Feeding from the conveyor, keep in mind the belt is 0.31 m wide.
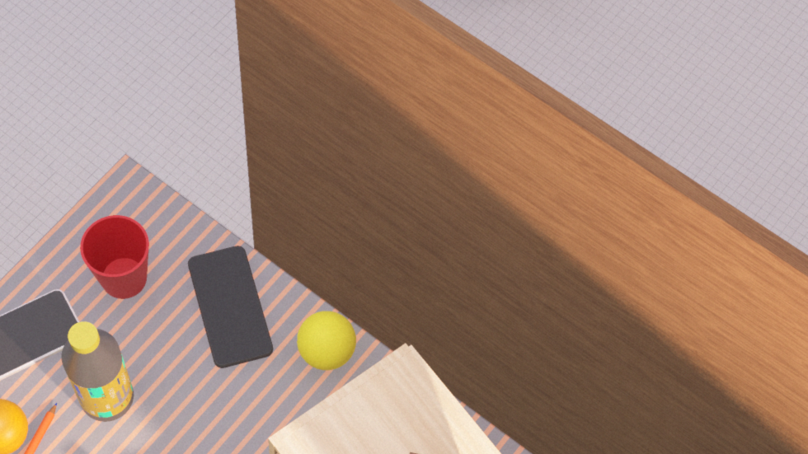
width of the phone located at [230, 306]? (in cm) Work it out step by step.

Depth ≈ 158.3 cm
Edges: (201, 314), (259, 298)
Size in the image = √((259 - 201)² + (314 - 298)²) = 60 px
Focal length ≈ 1370 px
Physical size = depth × size in the image / focal length = 158.3 × 60 / 1370 = 6.9 cm
